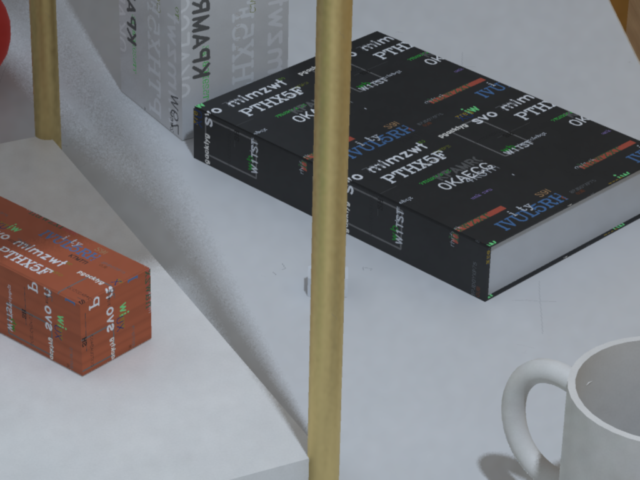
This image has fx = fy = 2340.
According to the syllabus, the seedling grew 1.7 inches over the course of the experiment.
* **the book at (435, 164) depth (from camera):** 46 inches
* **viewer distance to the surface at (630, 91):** 52 inches
